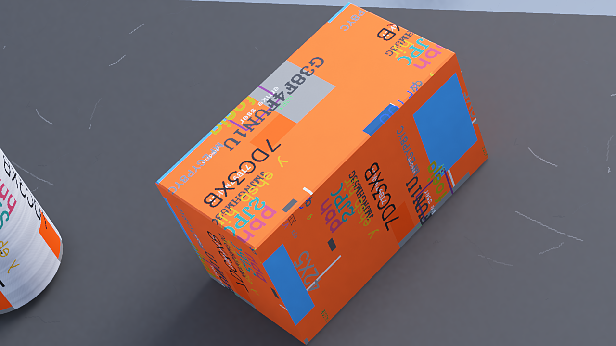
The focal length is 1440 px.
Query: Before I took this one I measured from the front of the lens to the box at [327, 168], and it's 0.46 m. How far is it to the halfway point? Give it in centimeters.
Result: 23 centimeters.
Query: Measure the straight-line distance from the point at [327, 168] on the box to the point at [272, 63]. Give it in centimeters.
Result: 13.2 centimeters.
